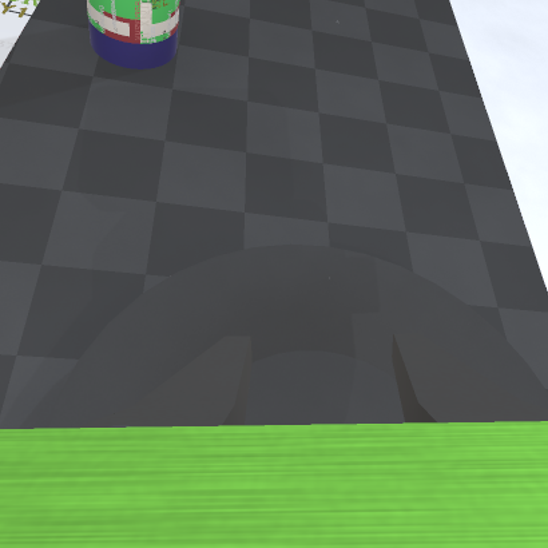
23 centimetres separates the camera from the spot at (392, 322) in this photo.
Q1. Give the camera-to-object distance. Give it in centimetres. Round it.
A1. 23 centimetres

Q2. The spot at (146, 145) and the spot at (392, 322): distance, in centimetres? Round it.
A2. About 14 centimetres

